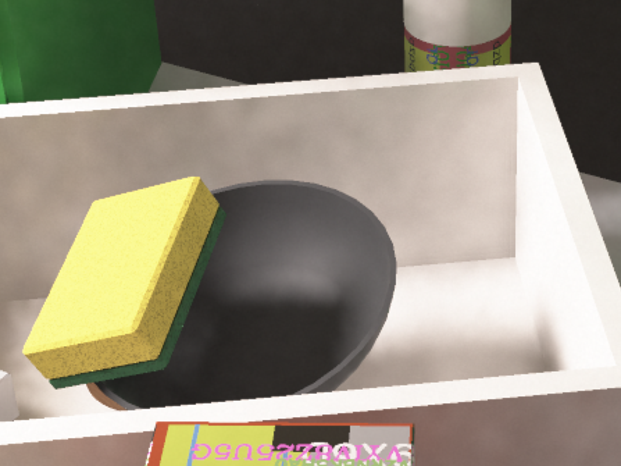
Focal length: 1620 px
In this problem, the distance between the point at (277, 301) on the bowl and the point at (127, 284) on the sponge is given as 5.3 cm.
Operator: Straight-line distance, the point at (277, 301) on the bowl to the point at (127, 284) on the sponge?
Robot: 5.3 cm
